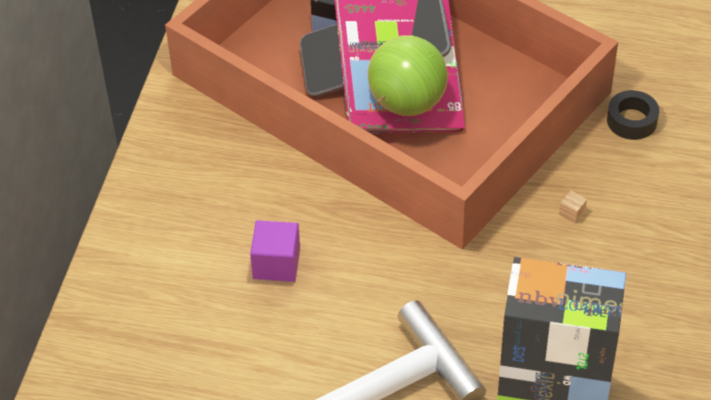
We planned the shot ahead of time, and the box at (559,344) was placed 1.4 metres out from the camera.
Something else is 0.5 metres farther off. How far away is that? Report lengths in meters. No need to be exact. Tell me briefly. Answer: Going by the figure you gave, it's 1.9 metres.
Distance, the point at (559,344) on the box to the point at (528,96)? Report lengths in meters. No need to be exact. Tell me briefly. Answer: Straight line: 0.4 metres.
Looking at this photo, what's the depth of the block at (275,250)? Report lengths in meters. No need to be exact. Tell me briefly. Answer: 1.6 metres from the camera.
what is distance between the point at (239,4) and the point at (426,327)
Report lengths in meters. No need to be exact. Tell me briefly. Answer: Straight line: 0.5 metres.
